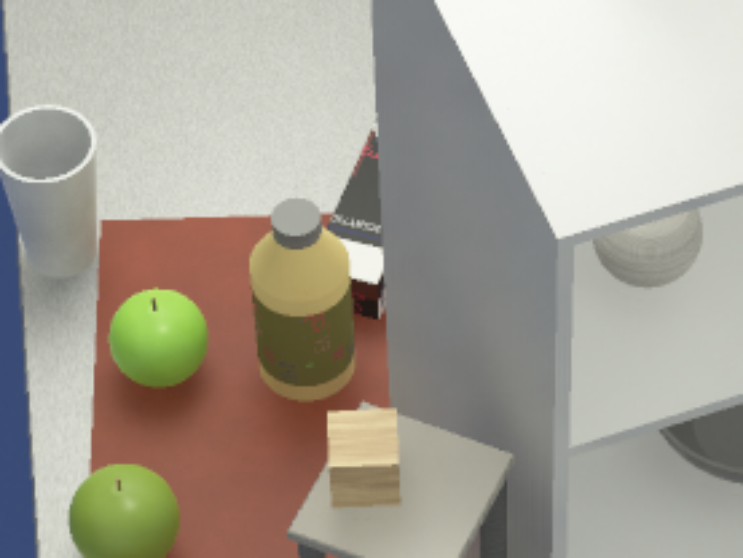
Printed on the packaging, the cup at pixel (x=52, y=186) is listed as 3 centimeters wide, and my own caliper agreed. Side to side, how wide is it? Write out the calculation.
True size = 3.0 cm (given)
No estimate is needed, so the answer is 3.0 cm.
